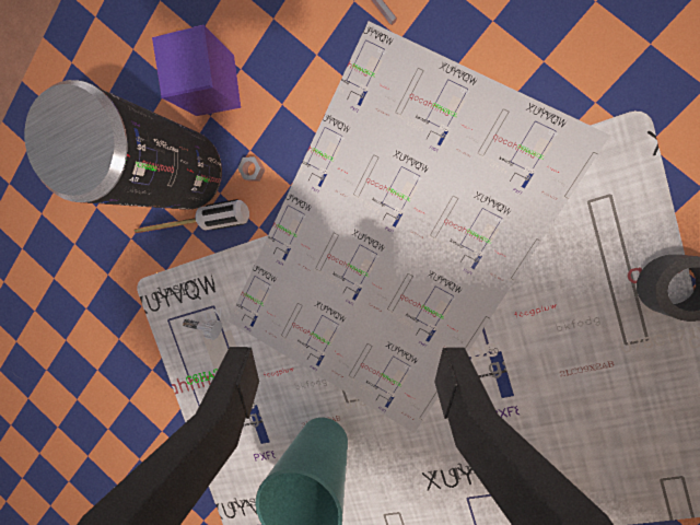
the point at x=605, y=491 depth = 268 mm
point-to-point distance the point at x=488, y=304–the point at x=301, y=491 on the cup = 233 mm
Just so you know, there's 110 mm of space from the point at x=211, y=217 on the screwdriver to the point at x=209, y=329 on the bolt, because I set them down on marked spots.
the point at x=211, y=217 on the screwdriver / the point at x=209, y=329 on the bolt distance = 110 mm
